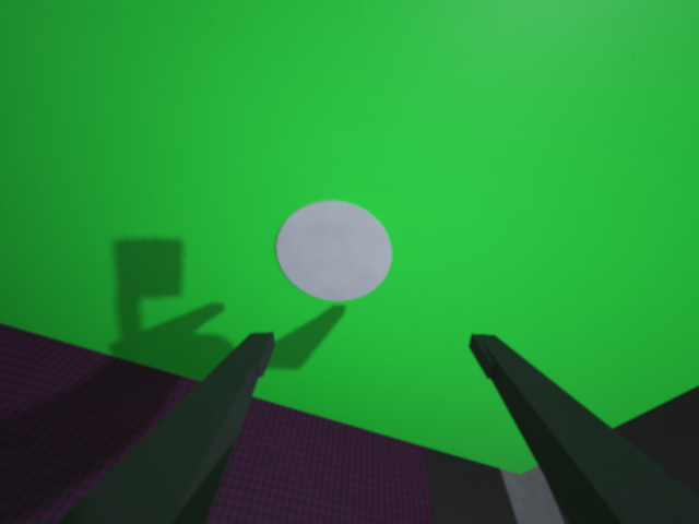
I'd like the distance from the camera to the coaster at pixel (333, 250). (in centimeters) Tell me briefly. I'd say 22.6 cm.
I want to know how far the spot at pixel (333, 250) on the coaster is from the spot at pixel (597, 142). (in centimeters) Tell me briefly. Somewhere around 18.8 cm.
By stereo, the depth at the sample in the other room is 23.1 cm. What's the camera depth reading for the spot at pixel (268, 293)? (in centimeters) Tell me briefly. I'd estimate 26.2 cm.
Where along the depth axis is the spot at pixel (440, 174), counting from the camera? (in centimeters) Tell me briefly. The camera is 19.1 cm from the spot at pixel (440, 174).
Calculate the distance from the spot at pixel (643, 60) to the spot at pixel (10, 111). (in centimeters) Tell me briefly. 39.2 cm
